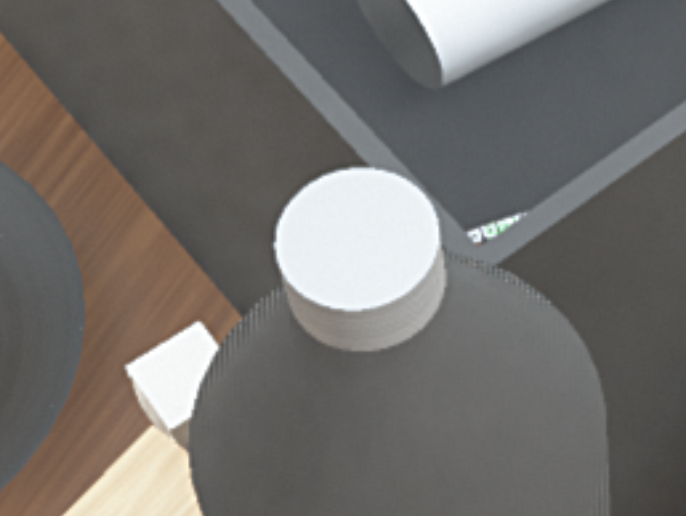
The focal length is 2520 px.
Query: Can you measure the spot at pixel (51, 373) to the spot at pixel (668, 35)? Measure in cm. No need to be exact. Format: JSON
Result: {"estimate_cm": 24}
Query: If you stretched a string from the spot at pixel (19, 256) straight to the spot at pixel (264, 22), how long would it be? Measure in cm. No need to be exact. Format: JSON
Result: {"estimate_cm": 24}
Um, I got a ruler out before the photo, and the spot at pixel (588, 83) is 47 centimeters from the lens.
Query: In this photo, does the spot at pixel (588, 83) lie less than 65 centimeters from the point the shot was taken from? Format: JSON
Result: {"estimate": true}
